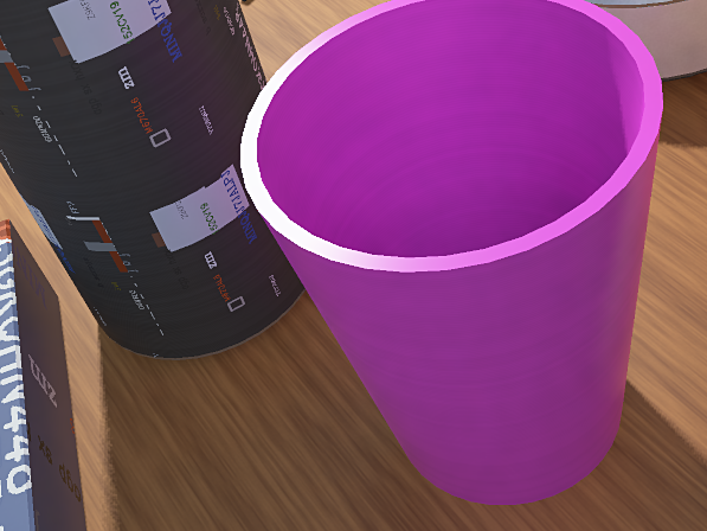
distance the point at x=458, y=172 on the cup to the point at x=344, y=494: 0.08 m
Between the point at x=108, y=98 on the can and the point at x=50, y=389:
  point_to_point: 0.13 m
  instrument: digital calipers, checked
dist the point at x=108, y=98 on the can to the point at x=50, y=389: 0.13 m
